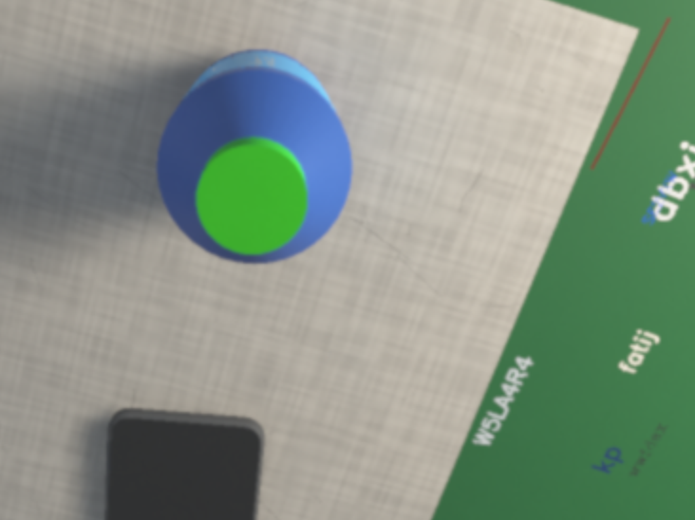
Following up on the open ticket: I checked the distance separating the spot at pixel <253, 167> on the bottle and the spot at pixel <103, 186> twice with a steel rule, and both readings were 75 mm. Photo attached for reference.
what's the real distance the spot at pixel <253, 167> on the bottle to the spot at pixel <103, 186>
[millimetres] You said it's 75 mm.
